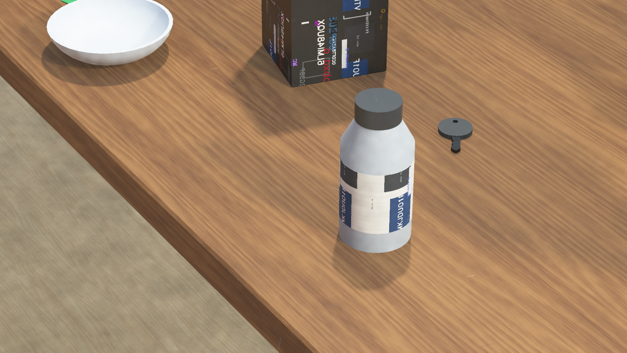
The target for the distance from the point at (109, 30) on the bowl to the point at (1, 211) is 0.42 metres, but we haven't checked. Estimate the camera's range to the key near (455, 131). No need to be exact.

1.15 metres

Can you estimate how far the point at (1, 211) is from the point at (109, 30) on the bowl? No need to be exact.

1.04 metres

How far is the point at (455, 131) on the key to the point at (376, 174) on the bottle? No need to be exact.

0.17 metres

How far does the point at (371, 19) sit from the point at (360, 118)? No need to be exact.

0.22 metres

